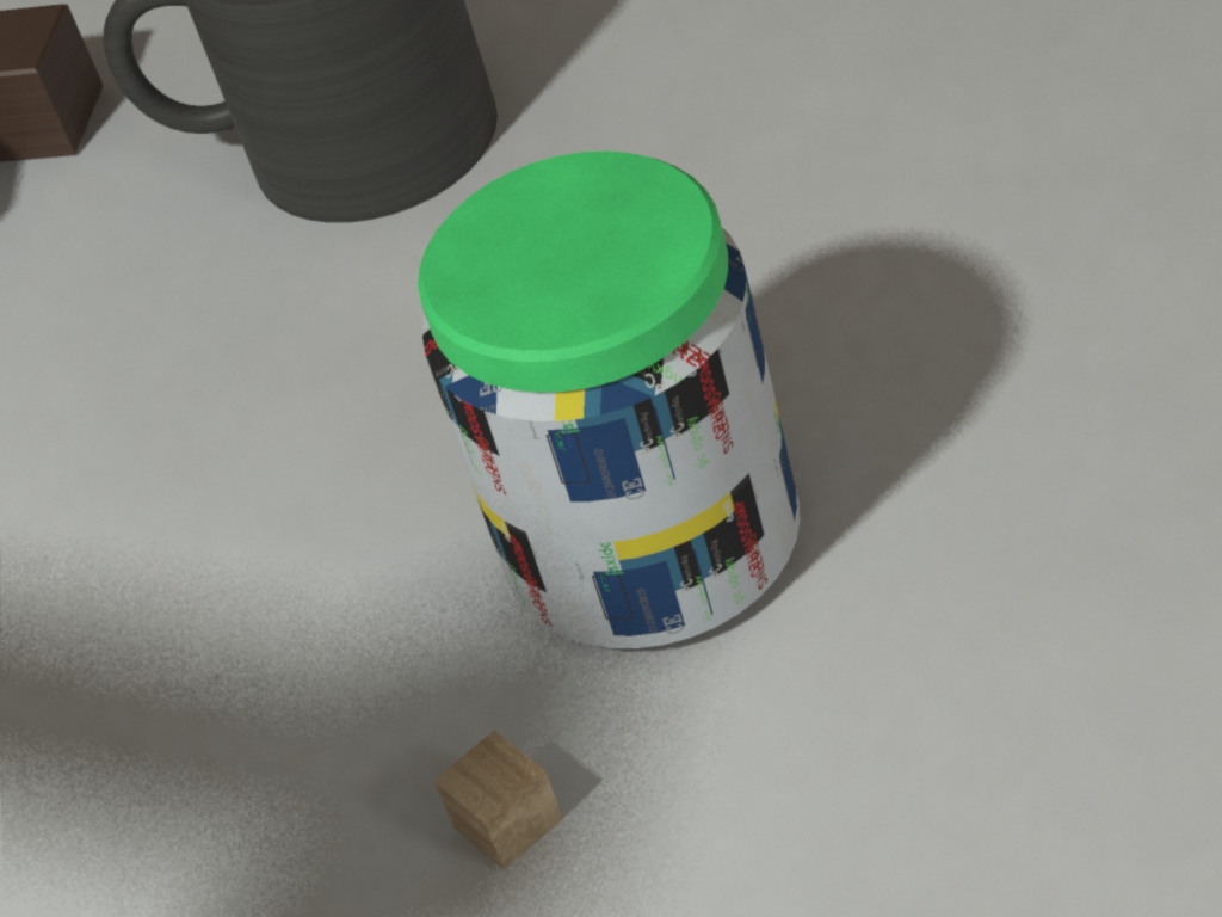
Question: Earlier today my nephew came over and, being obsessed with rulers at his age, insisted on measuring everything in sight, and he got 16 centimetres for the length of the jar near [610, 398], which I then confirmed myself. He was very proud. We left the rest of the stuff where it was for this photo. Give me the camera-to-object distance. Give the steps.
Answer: Real size = 16.0 cm, as given
Edges: (532, 164), (701, 632)
Size in pixels = √((701 - 532)² + (632 - 164)²) = 498 px
Focal length ≈ 2550 px
Depth = focal length · real size / size in pixels = 2550 · 16.0 / 498 = 81.9 cm
